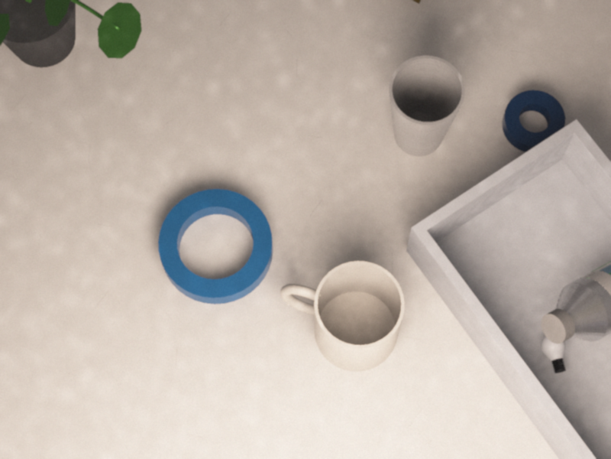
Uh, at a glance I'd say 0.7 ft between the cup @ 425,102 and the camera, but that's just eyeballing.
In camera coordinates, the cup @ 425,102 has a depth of 4.6 ft.
